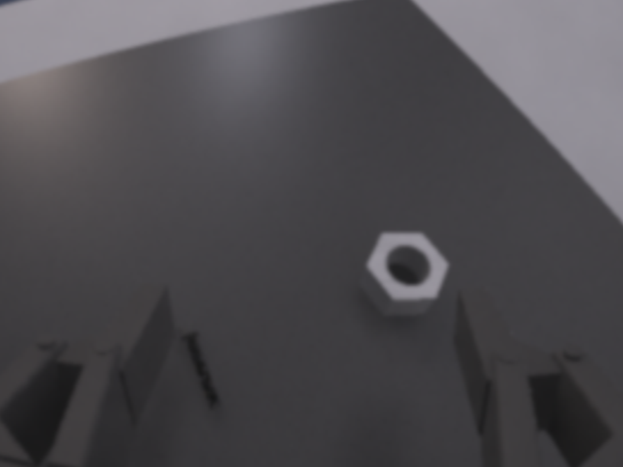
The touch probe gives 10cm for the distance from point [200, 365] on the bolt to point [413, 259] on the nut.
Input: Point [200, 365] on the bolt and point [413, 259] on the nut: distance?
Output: 10cm.
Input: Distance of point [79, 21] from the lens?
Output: Around 31.2cm.
